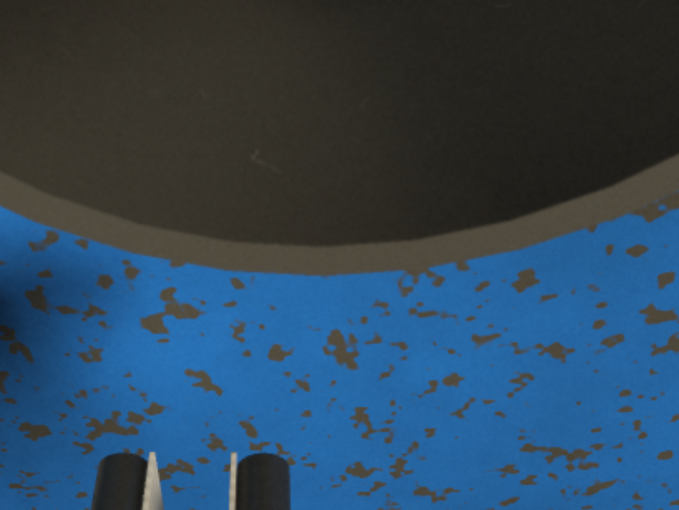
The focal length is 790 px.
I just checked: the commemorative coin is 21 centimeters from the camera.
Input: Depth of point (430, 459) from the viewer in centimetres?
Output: 24 centimeters.
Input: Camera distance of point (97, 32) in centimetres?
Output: 7.1 centimeters.
